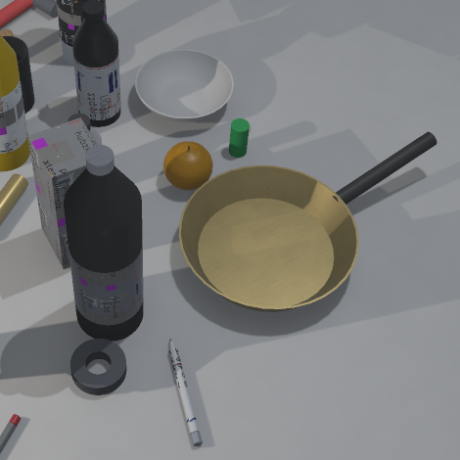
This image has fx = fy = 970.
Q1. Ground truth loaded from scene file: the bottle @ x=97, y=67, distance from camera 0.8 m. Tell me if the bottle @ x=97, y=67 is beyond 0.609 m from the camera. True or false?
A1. true

